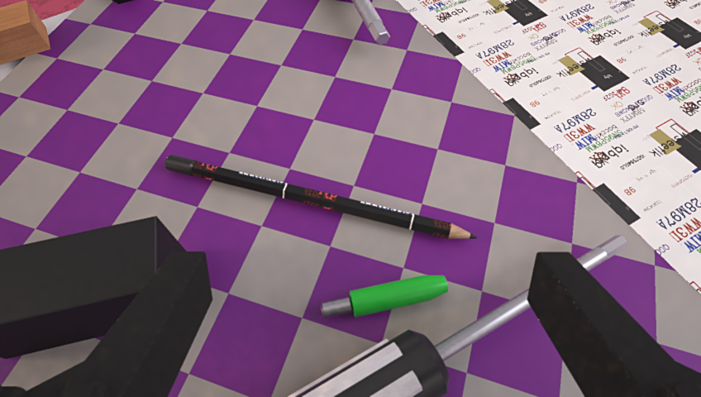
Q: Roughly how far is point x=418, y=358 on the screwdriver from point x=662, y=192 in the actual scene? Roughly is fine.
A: 13 centimeters
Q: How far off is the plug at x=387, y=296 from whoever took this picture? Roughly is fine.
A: 15 centimeters
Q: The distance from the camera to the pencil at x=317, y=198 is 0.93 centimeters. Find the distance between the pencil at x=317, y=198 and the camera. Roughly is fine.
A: About 17 centimeters, going by the photo. Is 0.93 centimeters a typo?
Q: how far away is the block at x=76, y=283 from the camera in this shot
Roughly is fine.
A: 13 centimeters
